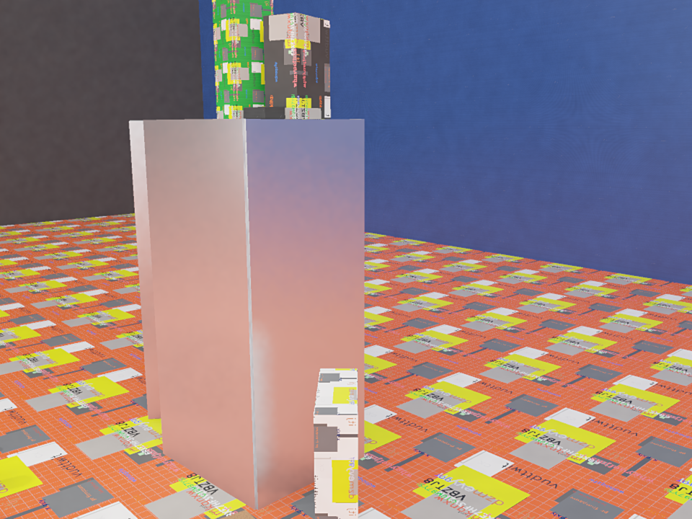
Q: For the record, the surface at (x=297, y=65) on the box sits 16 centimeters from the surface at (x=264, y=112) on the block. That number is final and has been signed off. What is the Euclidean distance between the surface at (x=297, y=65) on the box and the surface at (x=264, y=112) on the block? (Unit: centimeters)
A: 16 centimeters
